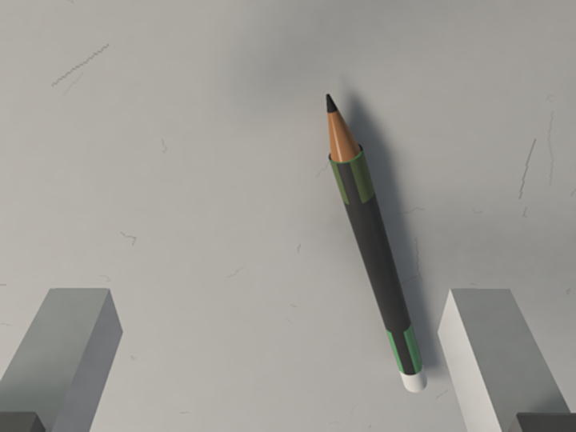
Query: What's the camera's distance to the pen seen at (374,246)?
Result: 14.6cm
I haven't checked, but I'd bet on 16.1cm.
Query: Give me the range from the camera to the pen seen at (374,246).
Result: 14.6cm
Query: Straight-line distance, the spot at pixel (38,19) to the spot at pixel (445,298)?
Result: 15cm
